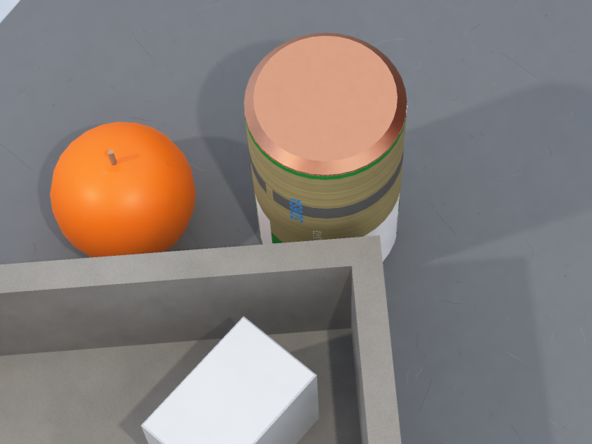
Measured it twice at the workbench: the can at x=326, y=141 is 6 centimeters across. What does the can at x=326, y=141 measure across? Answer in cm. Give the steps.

Actual size = 6.0 cm (your figure)
No estimate is needed, so the answer is 6.0 cm.
